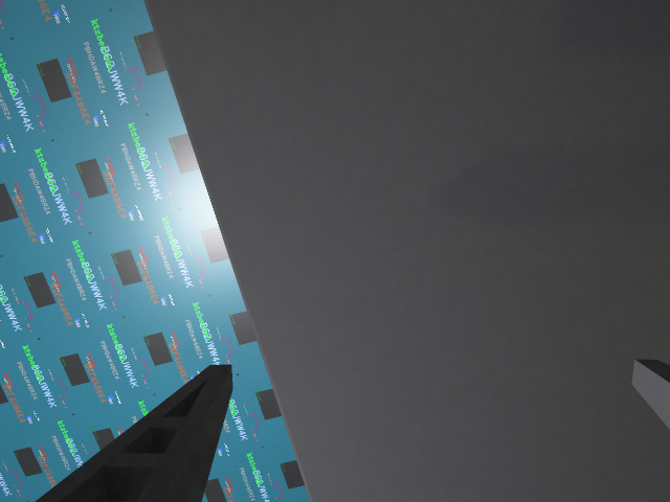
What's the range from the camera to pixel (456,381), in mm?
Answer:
~303 mm.
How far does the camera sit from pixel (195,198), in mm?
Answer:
~990 mm.
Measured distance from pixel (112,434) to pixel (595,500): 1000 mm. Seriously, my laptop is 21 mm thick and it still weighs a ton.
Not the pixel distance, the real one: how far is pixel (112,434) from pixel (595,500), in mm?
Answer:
1000 mm.
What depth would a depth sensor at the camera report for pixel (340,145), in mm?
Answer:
~268 mm.
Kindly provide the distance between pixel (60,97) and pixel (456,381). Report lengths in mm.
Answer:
~868 mm.
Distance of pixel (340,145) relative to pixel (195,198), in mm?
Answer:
~762 mm.
